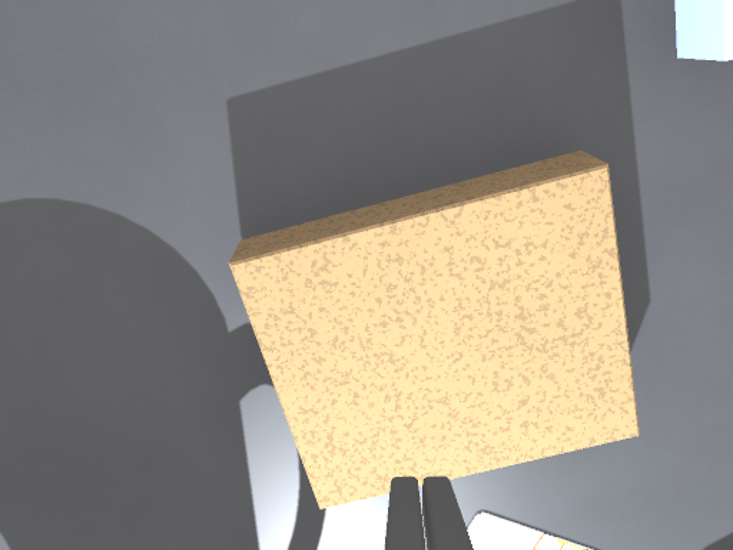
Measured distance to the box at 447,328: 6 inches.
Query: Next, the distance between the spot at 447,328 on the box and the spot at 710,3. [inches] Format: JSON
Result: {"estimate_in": 3.6}
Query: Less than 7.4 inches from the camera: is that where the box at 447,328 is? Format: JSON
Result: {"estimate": true}
